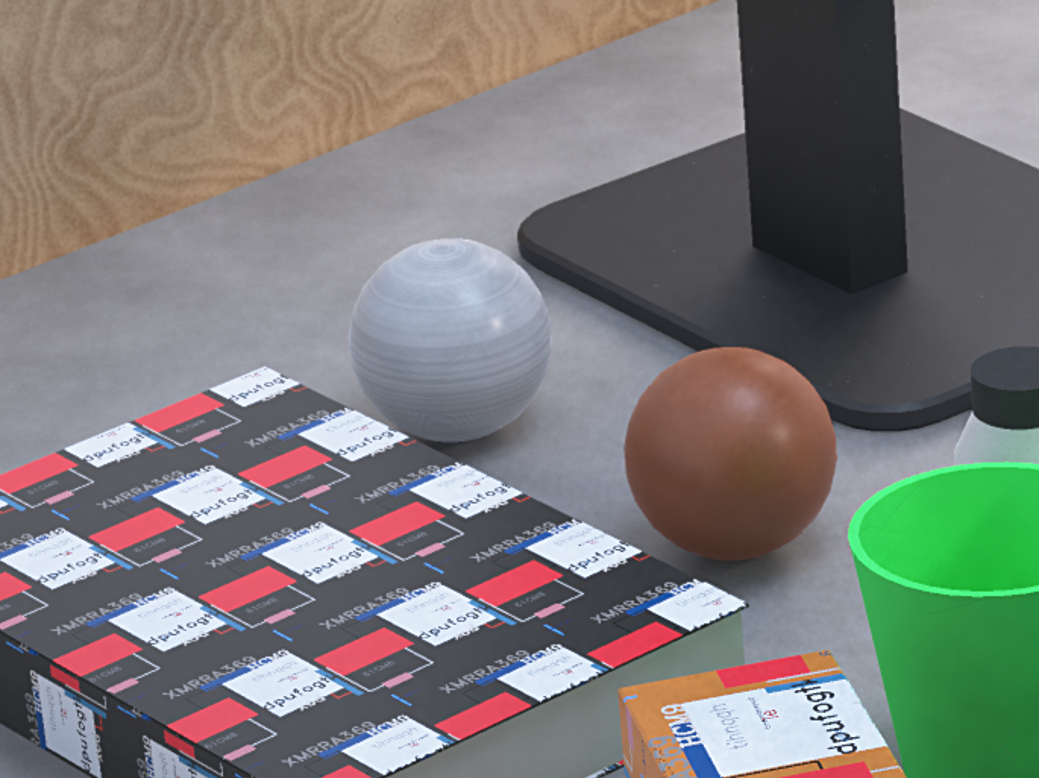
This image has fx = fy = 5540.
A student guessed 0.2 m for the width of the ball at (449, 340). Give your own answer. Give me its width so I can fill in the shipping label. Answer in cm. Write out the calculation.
Depth ≈ 180.3 cm
Opposite edges: (349, 339), (551, 339)
Size in pixels = 551 - 349 = 202 px
Actual size = depth × size in pixels / focal length = 180.3 × 202 / 5540 = 6.6 cm
